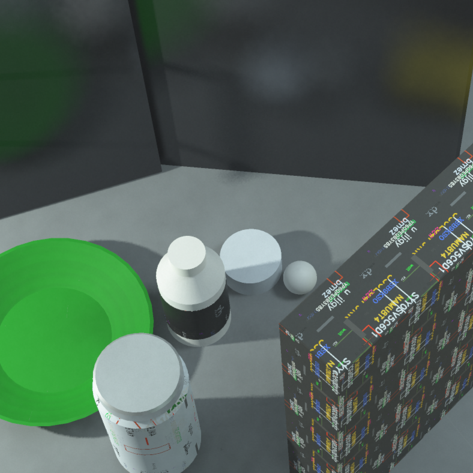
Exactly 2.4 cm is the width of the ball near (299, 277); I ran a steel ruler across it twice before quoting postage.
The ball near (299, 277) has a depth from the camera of 100.7 cm.
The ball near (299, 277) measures 2.4 cm across.
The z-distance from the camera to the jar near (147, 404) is 85.8 cm.
